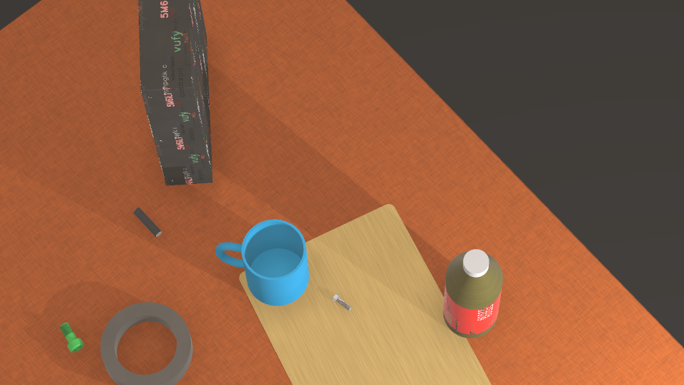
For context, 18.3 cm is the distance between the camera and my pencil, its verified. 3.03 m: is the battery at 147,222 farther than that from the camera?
no

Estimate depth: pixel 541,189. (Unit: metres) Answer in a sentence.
Pixel 541,189 is at a depth of 3.49 m.

